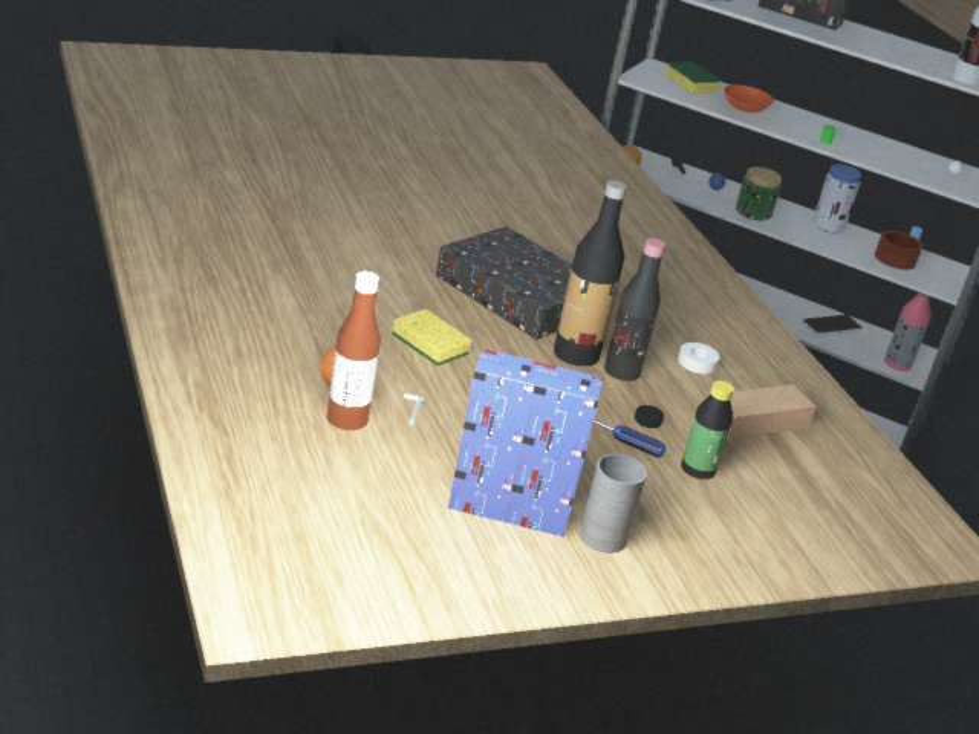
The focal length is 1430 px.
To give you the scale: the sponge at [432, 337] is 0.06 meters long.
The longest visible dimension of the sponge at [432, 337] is 0.06 meters.
